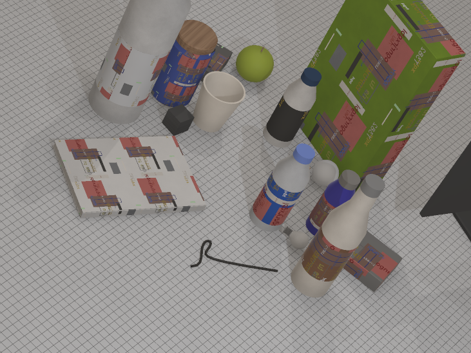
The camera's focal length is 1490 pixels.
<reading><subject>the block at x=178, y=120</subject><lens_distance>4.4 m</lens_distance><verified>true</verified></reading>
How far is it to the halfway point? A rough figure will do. That comes to 2.2 m.
